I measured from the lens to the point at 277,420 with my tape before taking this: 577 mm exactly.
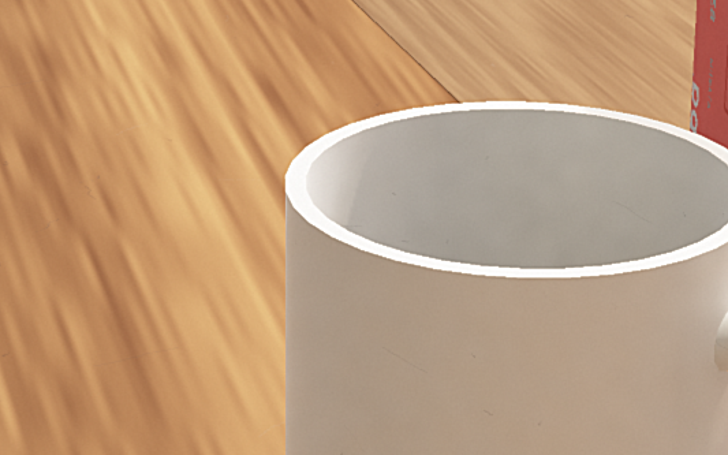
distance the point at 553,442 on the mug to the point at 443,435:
16 mm.
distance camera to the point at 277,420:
577 mm.
